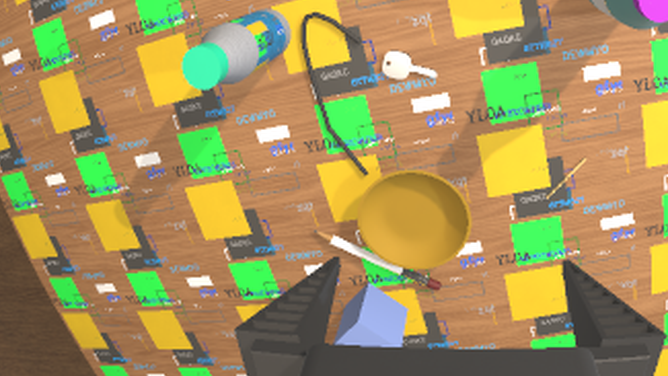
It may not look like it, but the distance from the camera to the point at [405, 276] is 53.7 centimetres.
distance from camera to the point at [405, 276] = 53.7 centimetres
